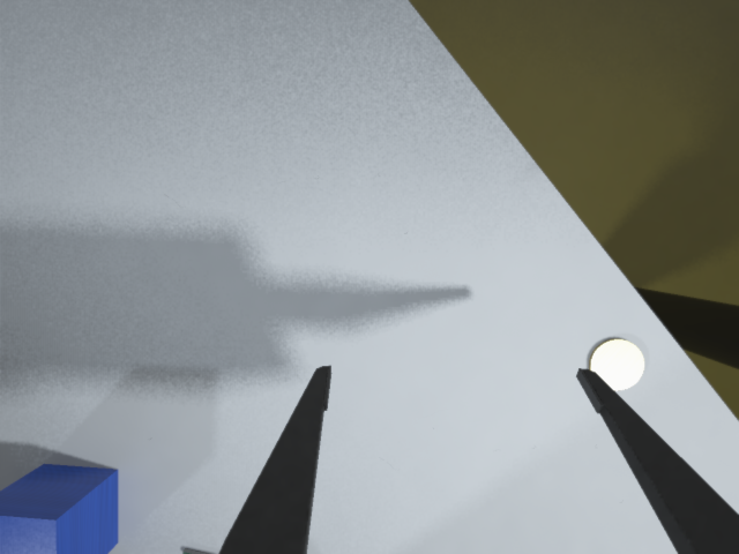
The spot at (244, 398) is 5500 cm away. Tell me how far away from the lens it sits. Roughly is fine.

5500 cm can't be right. It looks like about 21 cm.

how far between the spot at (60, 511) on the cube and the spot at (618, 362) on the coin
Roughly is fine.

26 cm

